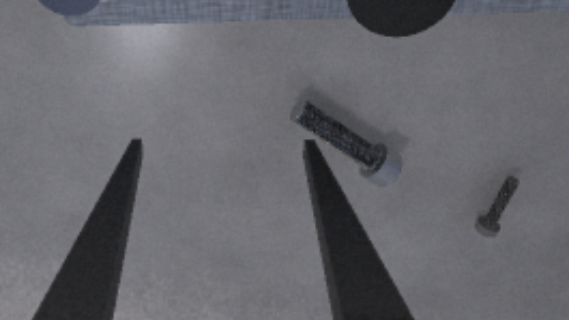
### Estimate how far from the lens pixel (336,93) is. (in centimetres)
about 38.1 cm

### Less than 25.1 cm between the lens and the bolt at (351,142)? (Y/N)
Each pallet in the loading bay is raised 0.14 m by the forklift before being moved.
N

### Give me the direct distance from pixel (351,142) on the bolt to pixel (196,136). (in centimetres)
about 10 cm

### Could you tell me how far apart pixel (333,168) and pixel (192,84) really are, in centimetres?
about 11.3 cm

